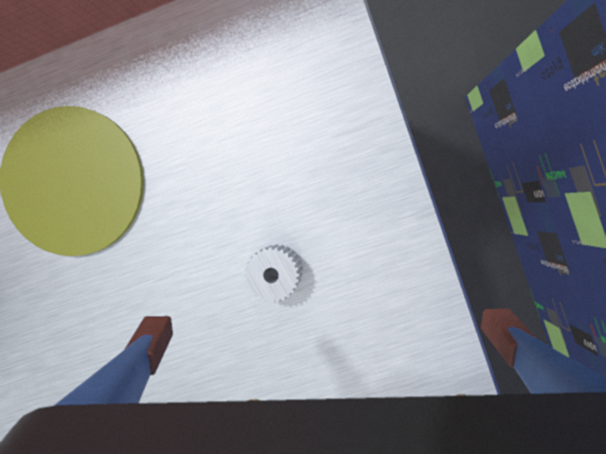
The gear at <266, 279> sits 9 inches from the camera.
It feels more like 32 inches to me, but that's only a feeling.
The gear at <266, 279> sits 9 inches from the camera.
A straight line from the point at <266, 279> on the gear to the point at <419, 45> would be 39 inches long.
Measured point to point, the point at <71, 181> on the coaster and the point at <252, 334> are 6 inches apart.
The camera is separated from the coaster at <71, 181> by 10 inches.
